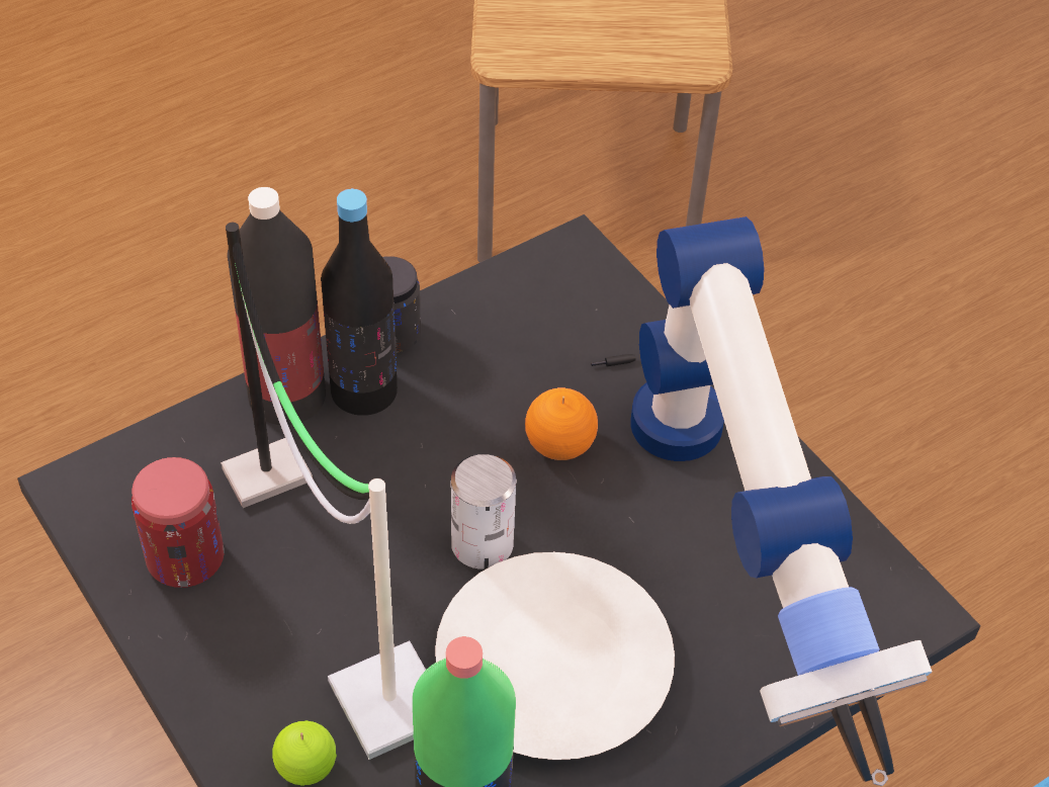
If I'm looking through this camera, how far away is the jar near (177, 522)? 1.72m
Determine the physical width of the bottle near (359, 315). 0.07m
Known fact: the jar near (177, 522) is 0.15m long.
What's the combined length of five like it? 0.75m
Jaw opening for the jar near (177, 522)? 0.08m
